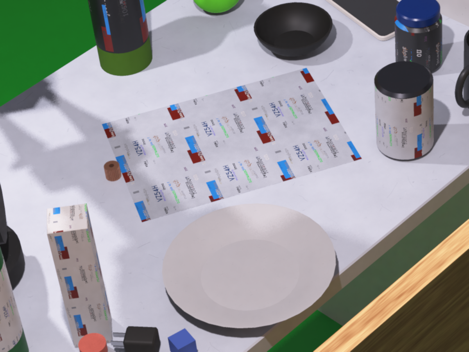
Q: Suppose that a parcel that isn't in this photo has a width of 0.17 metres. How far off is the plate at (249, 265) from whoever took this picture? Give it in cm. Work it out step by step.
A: Real span ≈ 20.6 cm
Edge pixels: (163, 280), (334, 251)
Span in pixels = √((334 − 163)² + (280 − 251)²) = 173 px
Focal length ≈ 1480 px
Distance from the camera = focal length × real span / span in pixels = 1480 × 20.6 / 173 = 176.2 cm
